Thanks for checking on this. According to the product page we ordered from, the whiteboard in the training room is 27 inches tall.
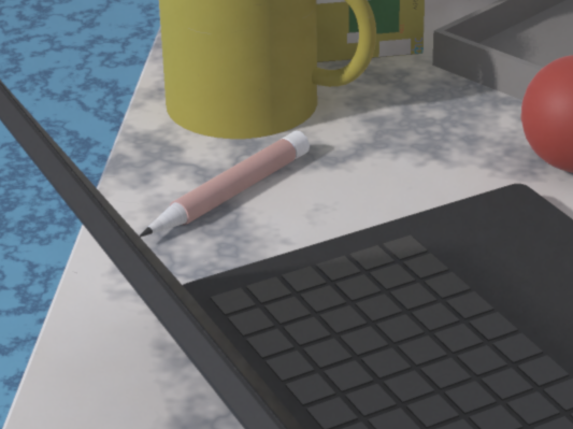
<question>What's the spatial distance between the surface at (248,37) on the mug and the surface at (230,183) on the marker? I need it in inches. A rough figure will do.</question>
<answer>3 inches</answer>
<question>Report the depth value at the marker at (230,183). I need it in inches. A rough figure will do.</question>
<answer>32 inches</answer>
